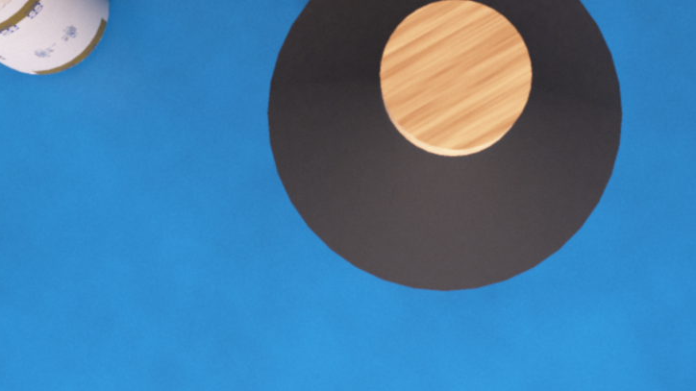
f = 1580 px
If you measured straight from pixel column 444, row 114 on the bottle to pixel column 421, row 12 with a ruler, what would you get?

2.1cm.

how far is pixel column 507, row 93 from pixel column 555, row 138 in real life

4.6cm.

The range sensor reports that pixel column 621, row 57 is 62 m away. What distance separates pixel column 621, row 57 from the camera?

I think there's been a mix-up: it looks like 62.2cm, not 62 m.

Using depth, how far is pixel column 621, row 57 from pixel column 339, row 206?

27.9cm.

